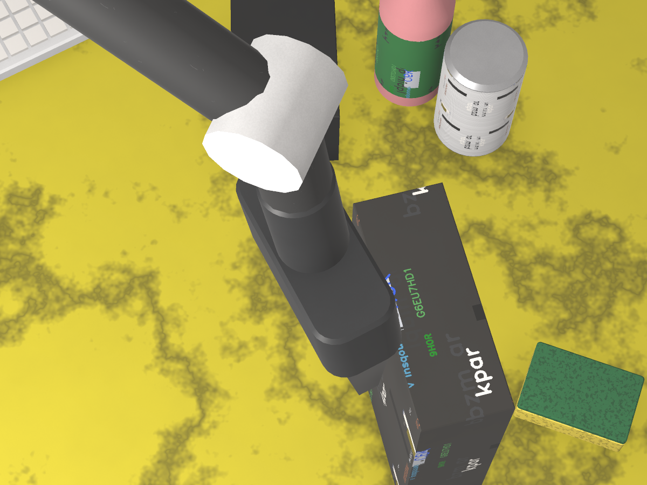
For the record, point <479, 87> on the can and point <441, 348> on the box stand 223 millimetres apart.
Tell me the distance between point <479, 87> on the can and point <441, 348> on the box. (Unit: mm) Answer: 223 millimetres
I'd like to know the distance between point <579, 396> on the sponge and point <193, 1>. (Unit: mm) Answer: 400 millimetres
